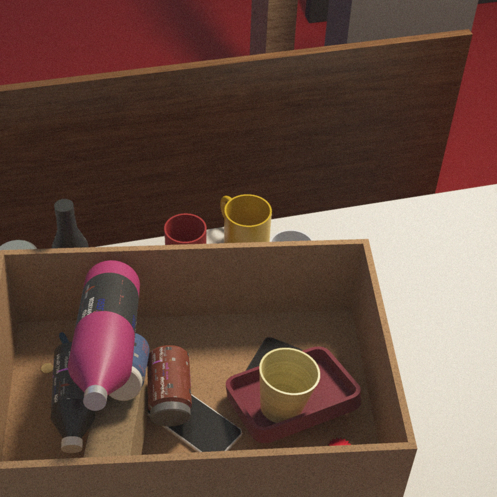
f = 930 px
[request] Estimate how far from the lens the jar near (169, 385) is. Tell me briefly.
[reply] That's 1.42m.
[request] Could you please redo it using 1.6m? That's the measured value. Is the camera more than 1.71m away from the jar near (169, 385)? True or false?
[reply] false
